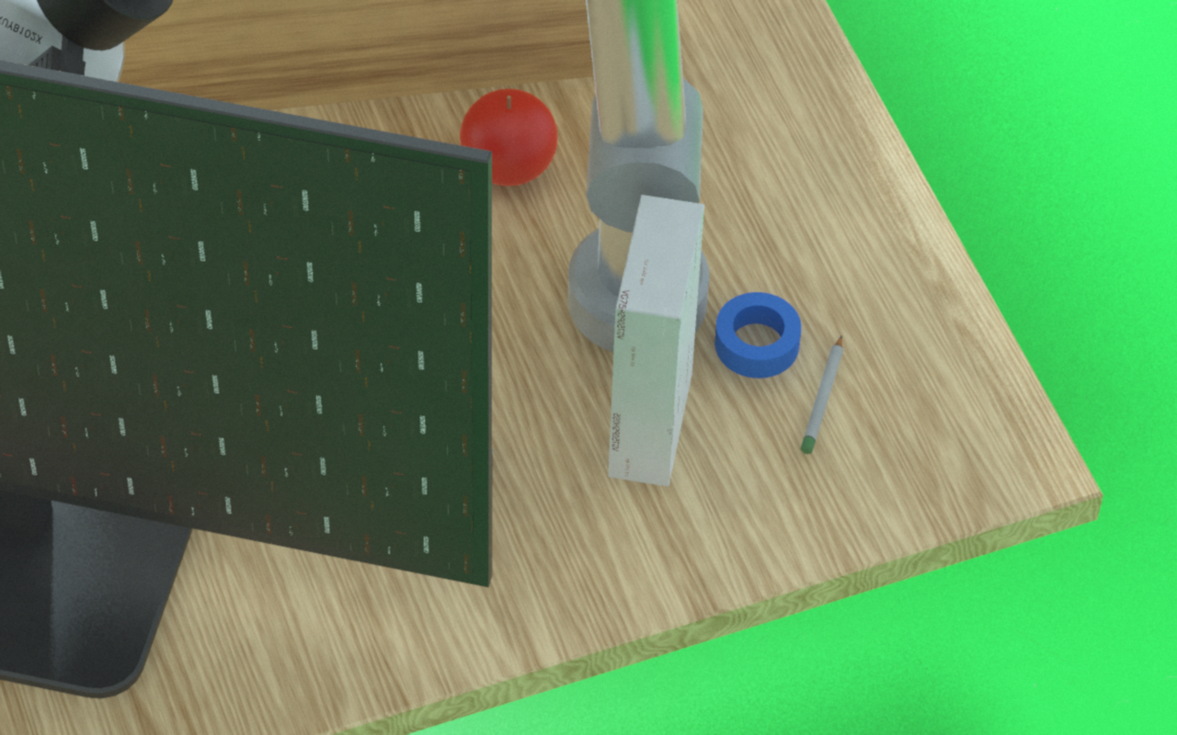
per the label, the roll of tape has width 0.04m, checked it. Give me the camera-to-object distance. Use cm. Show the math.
Actual size ≈ 4.0 cm (from the question)
Opposite edges: (715, 330), (799, 339)
Size in the image = √((799 − 715)² + (339 − 330)²) = 84 px
Focal length ≈ 3590 px
Distance from the camera = focal length × actual size ÷ size in the image = 3590 × 4.0 ÷ 84 = 171.0 cm
